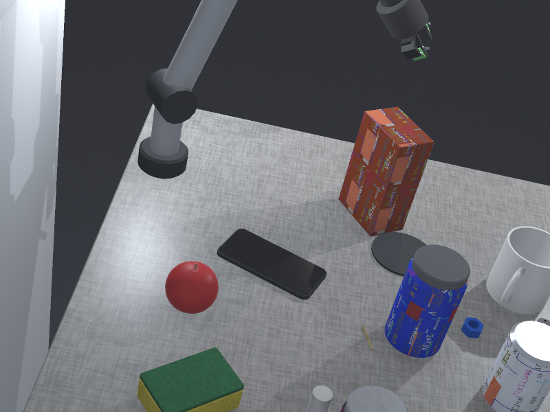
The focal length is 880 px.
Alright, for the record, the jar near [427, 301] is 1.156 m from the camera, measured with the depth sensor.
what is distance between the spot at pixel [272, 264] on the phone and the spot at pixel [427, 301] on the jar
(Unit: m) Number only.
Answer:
0.258
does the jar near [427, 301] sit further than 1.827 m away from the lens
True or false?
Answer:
false
